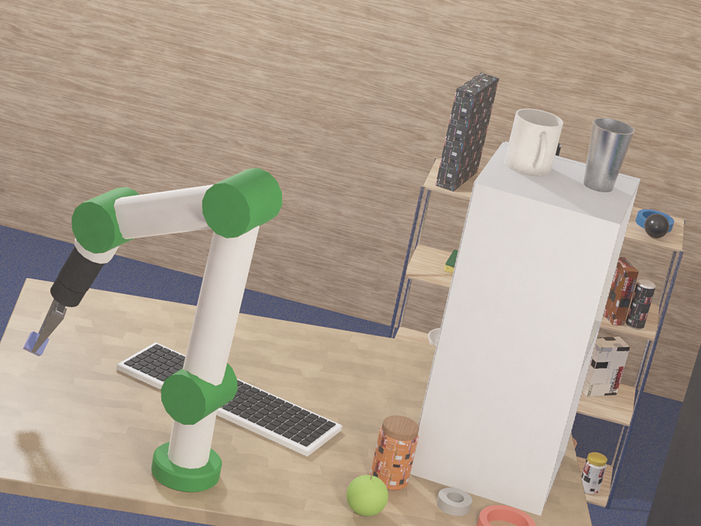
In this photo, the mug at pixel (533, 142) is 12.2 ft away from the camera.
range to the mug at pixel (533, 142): 12.2 ft.
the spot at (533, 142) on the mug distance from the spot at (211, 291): 2.5 ft.
